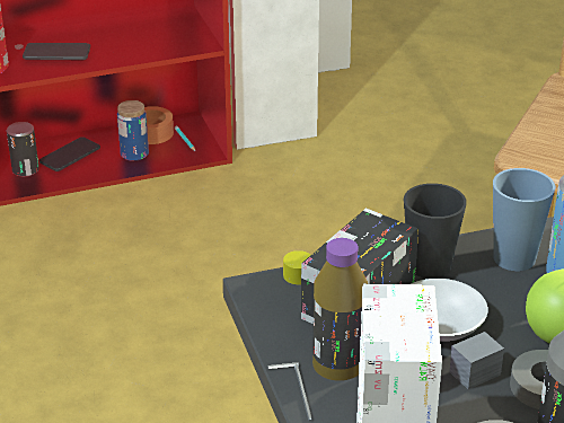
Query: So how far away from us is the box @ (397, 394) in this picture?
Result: 109.4 cm or so.
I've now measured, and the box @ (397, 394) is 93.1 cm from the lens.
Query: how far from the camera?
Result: It's 93.1 cm.
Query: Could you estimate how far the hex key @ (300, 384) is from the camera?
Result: That's 110.4 cm.
